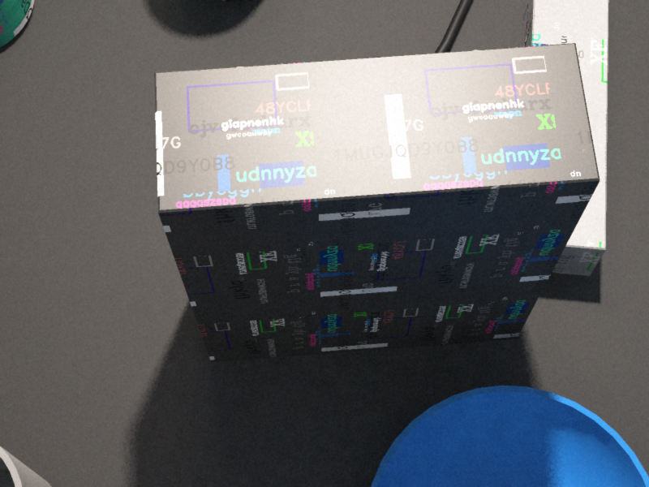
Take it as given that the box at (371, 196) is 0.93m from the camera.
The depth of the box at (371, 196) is 0.93m.
